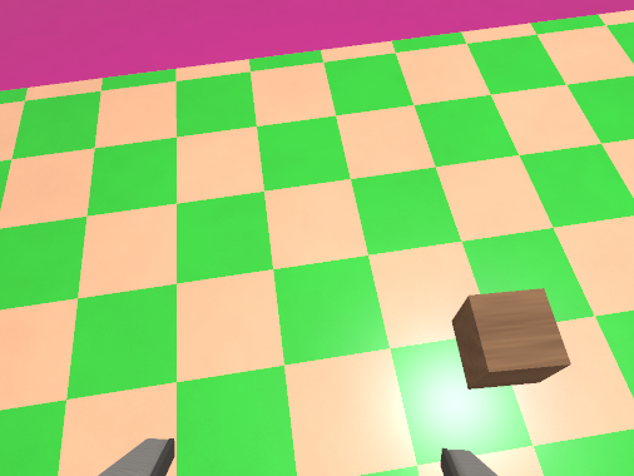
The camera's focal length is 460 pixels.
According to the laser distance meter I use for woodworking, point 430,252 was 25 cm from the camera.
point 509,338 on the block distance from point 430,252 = 7 cm.
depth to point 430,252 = 25 cm.
